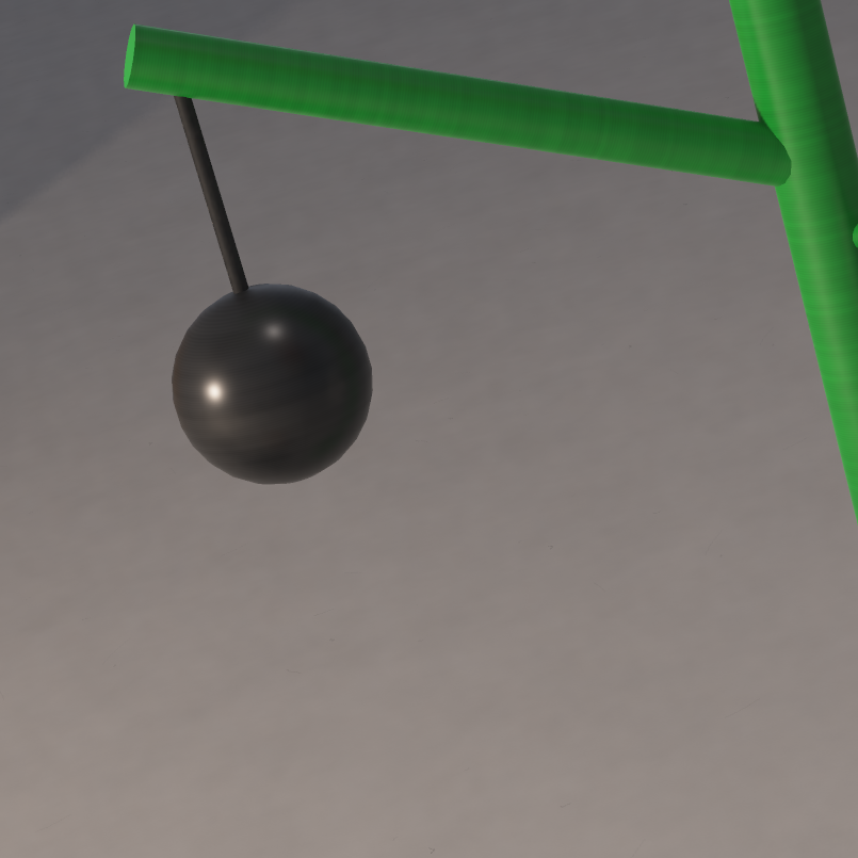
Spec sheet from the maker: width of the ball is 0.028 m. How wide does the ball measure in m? 0.028
